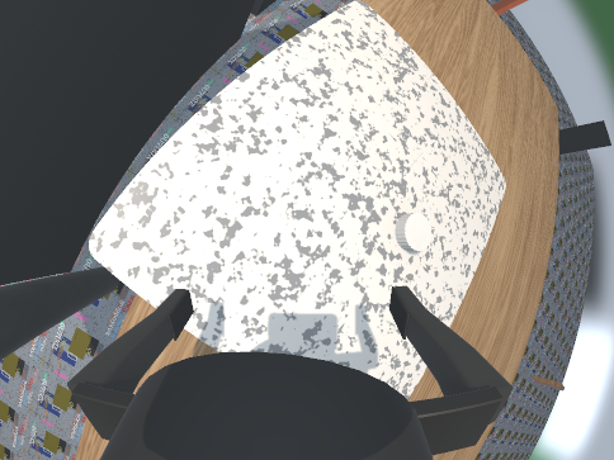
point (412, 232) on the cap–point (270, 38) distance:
48.6 inches
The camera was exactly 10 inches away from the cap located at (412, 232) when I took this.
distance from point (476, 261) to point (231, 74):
39.9 inches
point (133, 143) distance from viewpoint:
28.8 inches
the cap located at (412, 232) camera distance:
10 inches
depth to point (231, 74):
37.8 inches
